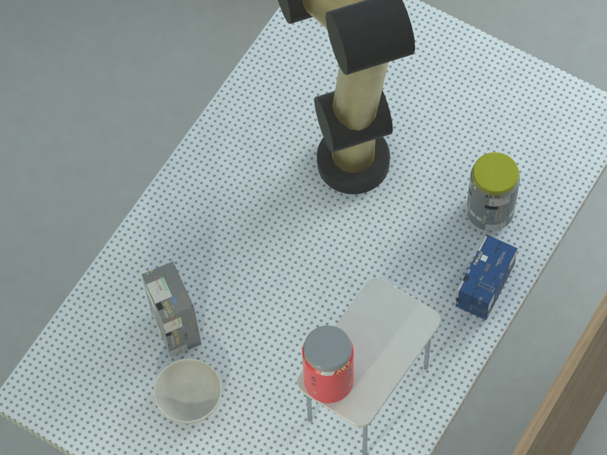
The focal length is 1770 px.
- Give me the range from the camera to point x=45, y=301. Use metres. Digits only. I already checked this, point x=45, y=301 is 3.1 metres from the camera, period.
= 3.1
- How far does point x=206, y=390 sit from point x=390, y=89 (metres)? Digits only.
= 0.54
